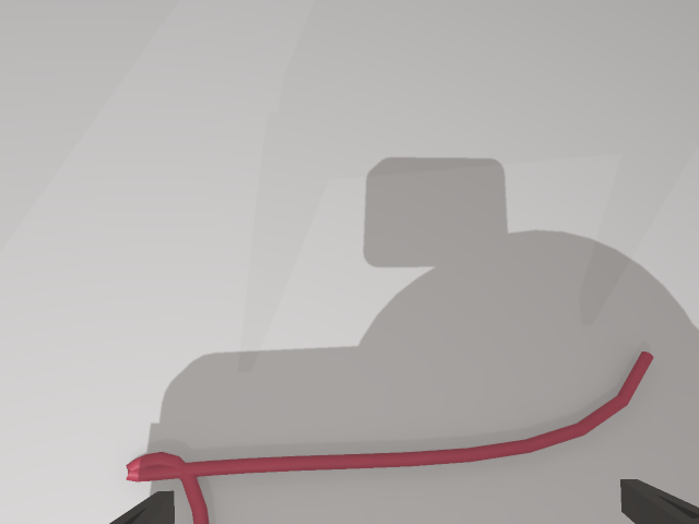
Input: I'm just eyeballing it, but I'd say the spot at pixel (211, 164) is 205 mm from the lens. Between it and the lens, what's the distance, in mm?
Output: ~195 mm.
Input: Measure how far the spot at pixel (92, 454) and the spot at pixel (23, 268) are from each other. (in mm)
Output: ~61 mm.
